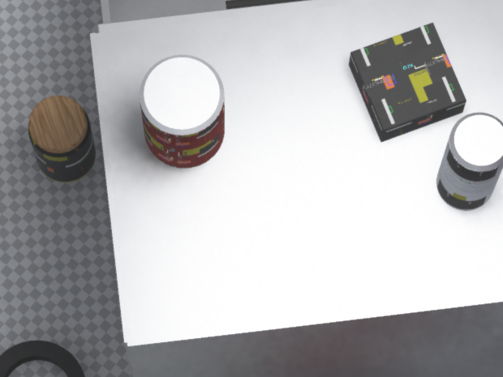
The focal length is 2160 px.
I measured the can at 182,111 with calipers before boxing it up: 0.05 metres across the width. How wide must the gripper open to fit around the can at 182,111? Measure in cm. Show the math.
Physical size ~ 5.0 cm, as given
Answer: 5.0 cm
